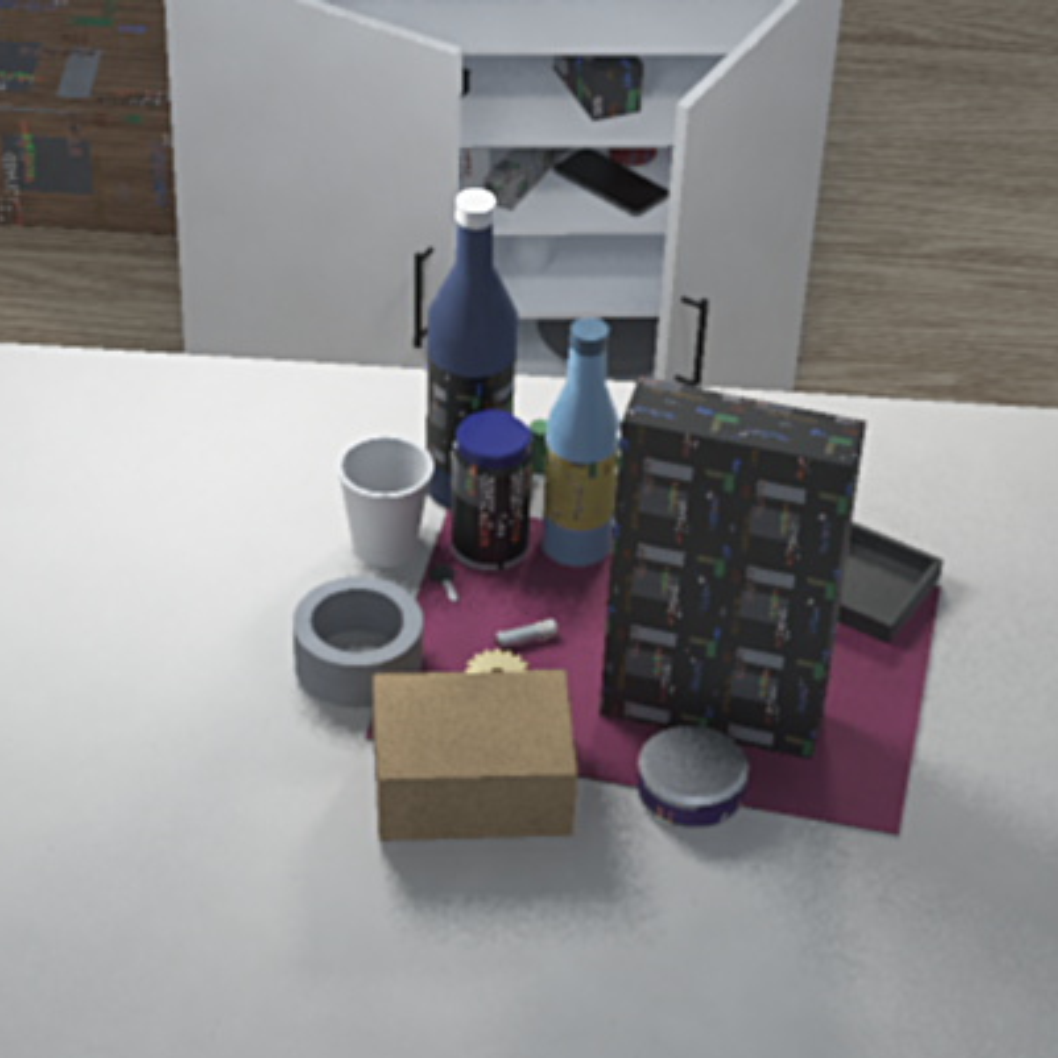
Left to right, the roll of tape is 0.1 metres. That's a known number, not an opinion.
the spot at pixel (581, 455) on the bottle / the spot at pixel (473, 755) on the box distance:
0.31 metres.
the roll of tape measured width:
0.1 metres.
